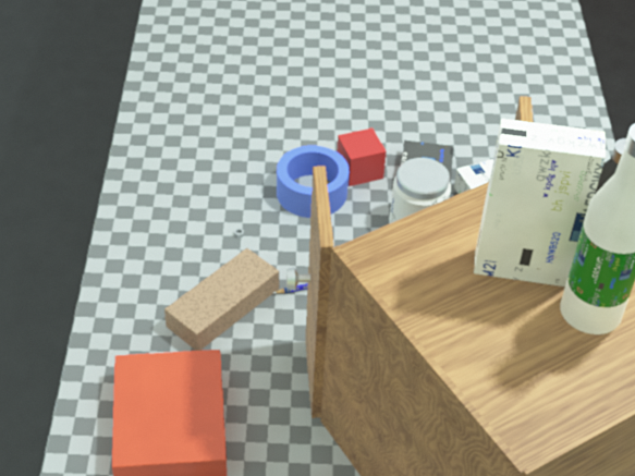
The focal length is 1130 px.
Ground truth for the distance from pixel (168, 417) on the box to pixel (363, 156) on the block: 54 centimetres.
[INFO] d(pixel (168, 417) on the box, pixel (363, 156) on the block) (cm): 54
